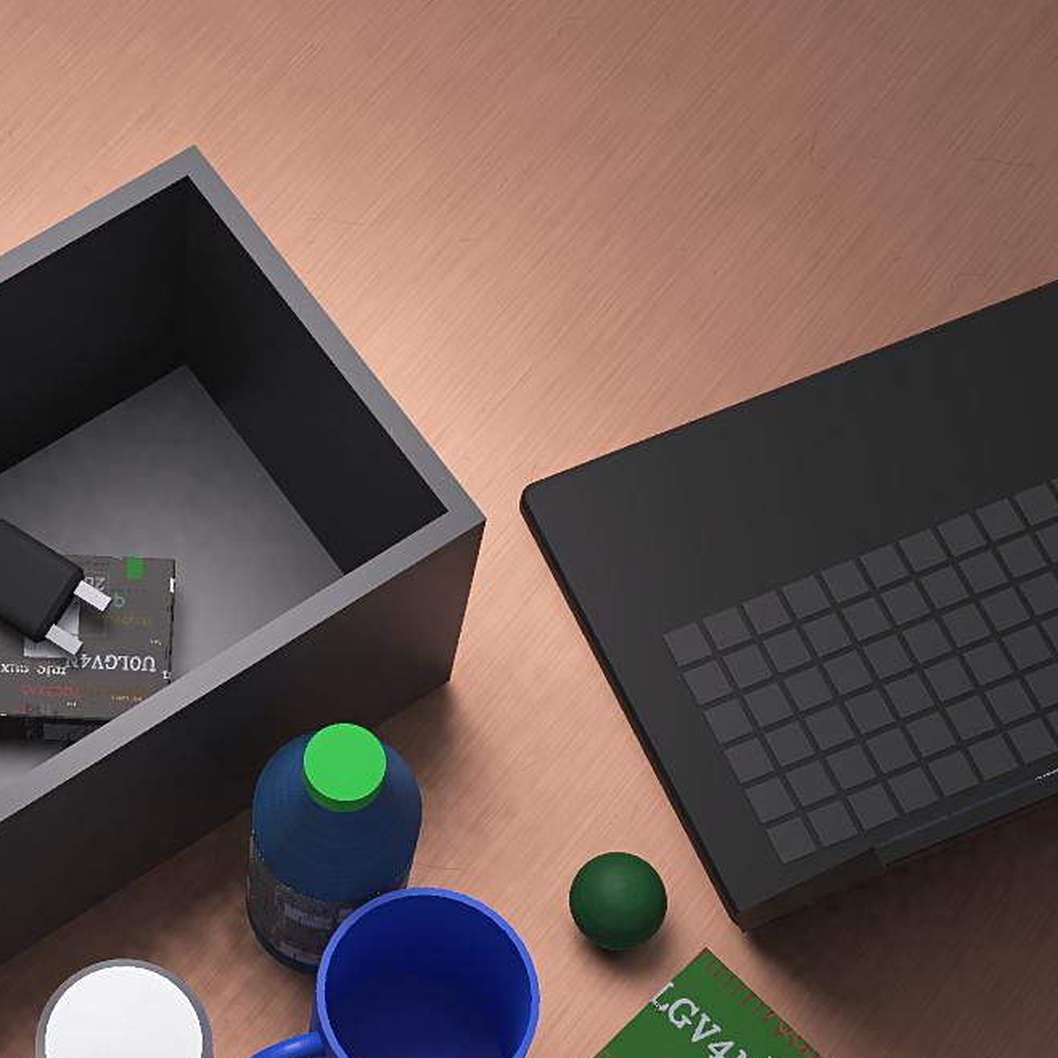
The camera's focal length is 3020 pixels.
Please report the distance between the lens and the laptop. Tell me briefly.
Close to 51.5 in.
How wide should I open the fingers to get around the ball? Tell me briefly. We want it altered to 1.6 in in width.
1.5 in or so.
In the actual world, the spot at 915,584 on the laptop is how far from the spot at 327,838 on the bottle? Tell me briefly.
It's about 13.1 in.
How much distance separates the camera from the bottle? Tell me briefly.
44.5 in from the camera.
